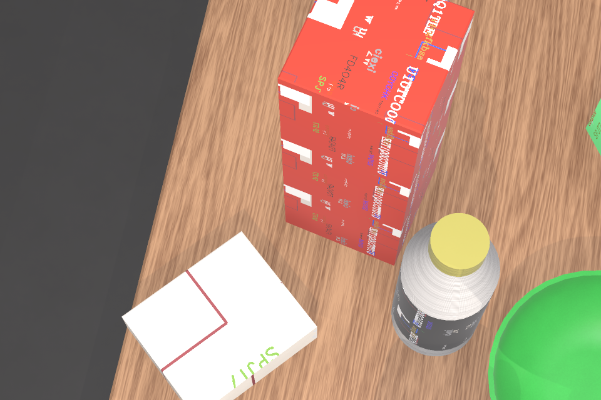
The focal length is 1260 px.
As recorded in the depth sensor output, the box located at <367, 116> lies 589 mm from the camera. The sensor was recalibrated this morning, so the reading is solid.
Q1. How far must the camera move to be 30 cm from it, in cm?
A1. 28.9 cm.

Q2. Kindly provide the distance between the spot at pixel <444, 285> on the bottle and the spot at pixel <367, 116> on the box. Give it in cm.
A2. 11.1 cm.

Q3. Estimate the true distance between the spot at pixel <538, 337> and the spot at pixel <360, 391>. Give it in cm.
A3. 11 cm.

